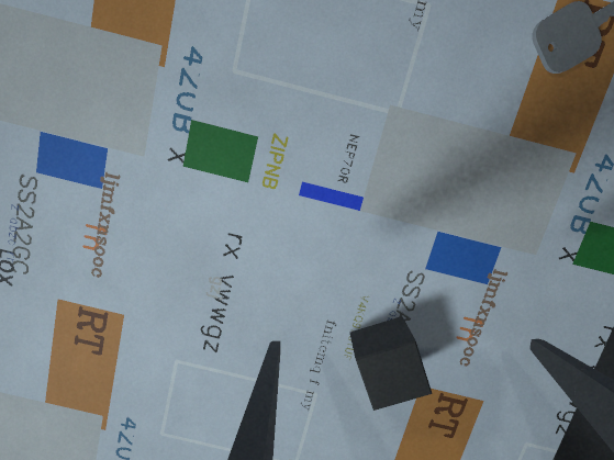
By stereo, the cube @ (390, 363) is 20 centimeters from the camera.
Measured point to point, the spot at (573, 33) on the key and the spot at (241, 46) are 15.9 centimeters apart.
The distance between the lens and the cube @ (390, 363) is 20 centimeters.
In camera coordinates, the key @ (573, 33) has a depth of 19.5 centimeters.
